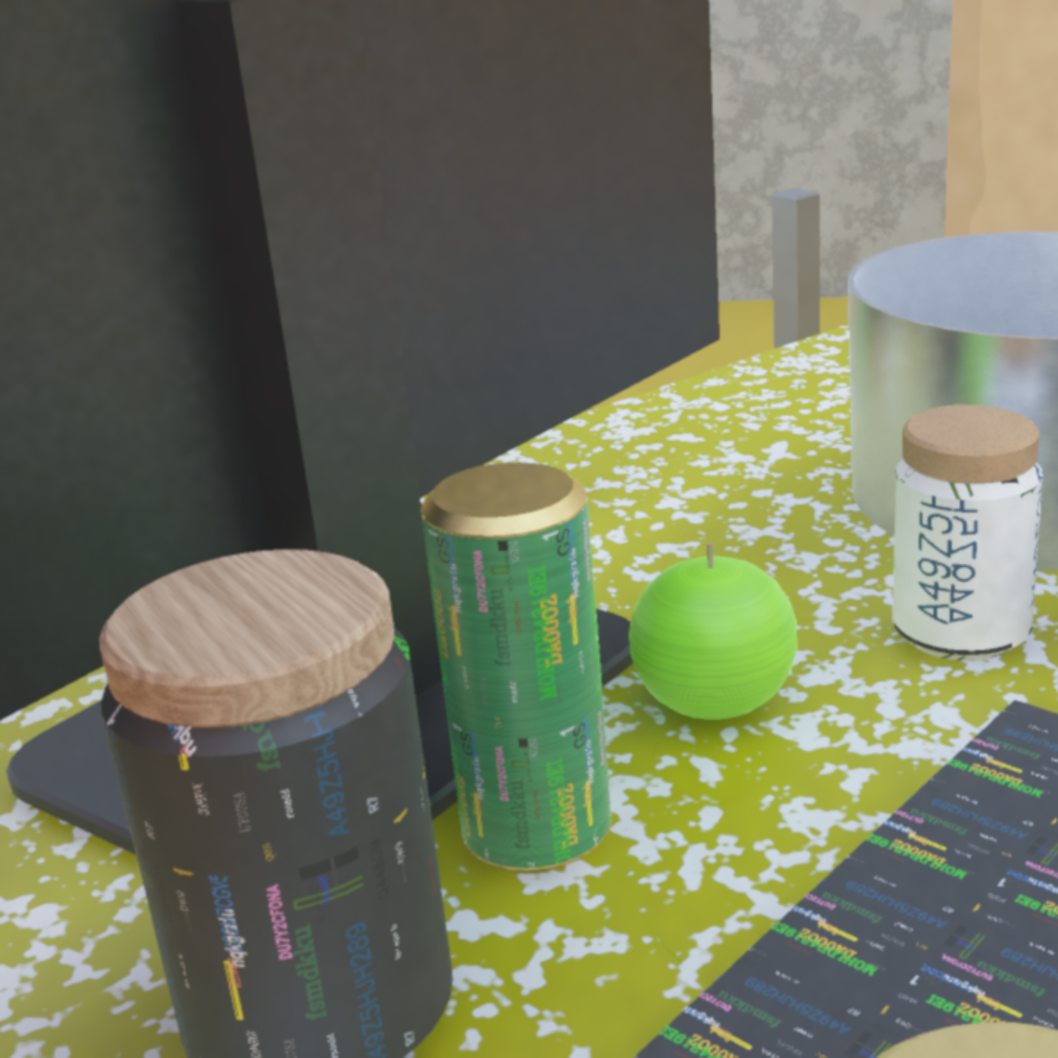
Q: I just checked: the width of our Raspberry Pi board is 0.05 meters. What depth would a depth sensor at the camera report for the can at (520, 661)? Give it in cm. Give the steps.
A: Real span ≈ 13.9 cm
Endpoints: (500, 463), (537, 870)
Span in pixels = √((537 - 500)² + (870 - 463)²) = 409 px
Focal length ≈ 1470 px
Distance from the camera = focal length · real span / span in pixels = 1470 · 13.9 / 409 = 50.0 cm
